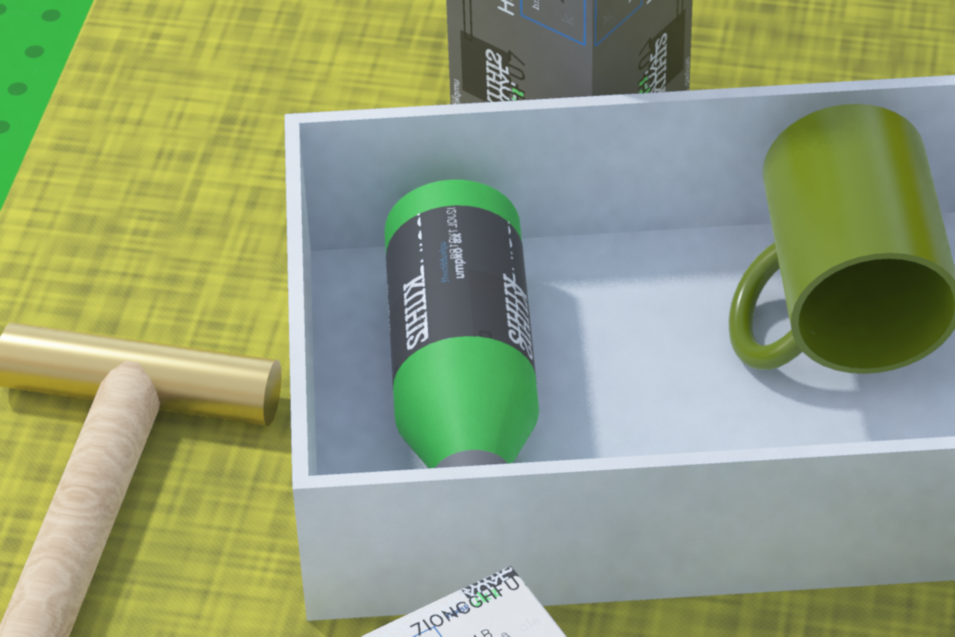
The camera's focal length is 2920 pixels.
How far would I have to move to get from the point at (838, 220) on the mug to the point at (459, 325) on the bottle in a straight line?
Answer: 5.9 in.
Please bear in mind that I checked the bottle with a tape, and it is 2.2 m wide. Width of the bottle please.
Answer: About 2.2 in, going by the photo. Is 2.2 m a typo?
